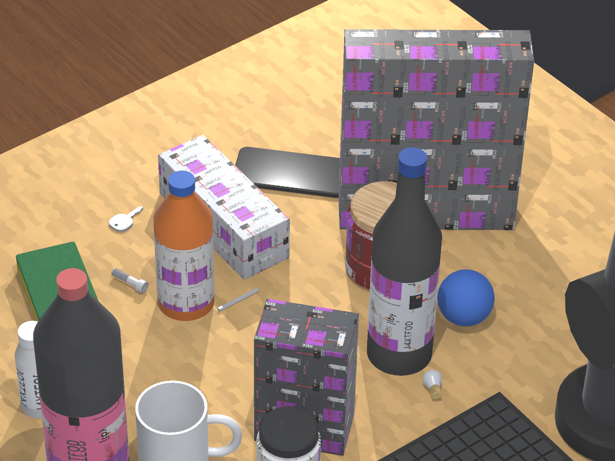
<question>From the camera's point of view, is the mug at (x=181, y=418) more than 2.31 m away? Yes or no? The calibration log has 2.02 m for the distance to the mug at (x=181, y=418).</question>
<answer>No.</answer>
